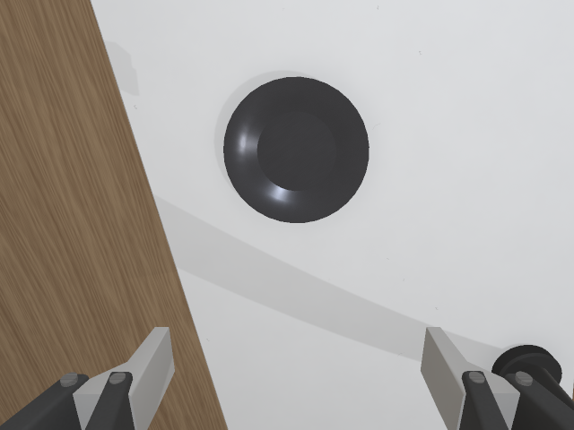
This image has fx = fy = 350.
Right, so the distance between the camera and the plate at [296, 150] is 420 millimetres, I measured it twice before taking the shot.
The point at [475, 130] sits 403 millimetres from the camera.
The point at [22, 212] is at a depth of 1356 millimetres.
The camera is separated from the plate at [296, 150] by 420 millimetres.
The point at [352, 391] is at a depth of 536 millimetres.
